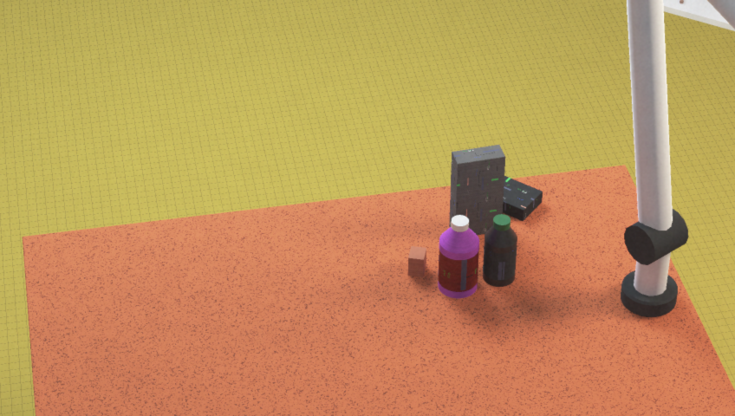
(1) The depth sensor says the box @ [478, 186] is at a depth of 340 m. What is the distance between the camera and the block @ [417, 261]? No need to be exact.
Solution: around 332 centimetres
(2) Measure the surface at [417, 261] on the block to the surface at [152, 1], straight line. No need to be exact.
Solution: around 214 centimetres
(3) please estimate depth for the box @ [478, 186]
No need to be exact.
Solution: I think there's been a mix-up: it looks like 336 centimetres, not 340 m.
